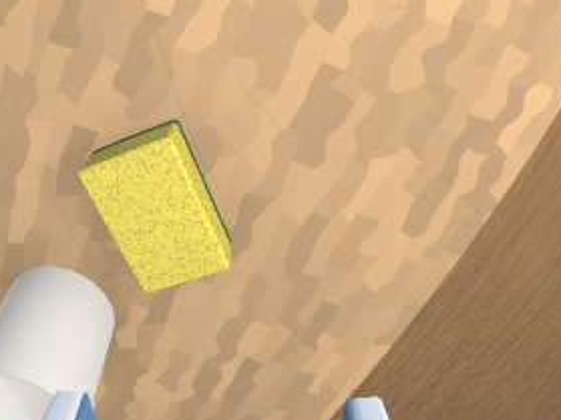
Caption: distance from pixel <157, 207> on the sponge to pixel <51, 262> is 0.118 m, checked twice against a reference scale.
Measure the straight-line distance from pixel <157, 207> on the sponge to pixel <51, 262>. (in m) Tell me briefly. Straight-line distance, pixel <157, 207> on the sponge to pixel <51, 262>: 0.118 m.
